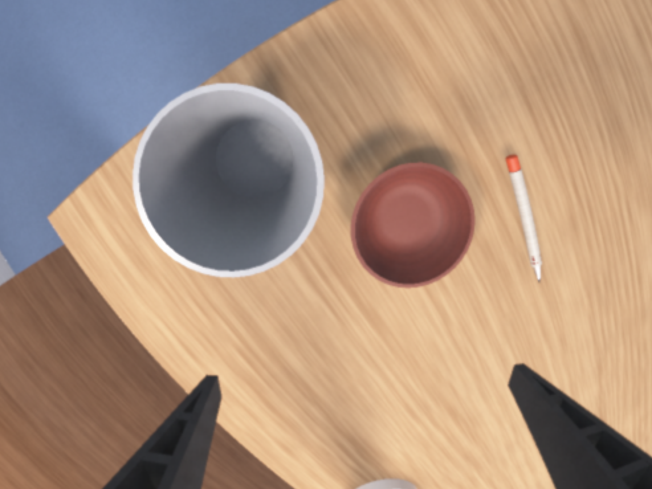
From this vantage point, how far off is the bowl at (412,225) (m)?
0.287
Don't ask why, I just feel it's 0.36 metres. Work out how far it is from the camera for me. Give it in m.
0.287
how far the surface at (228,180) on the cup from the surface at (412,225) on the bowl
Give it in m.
0.141
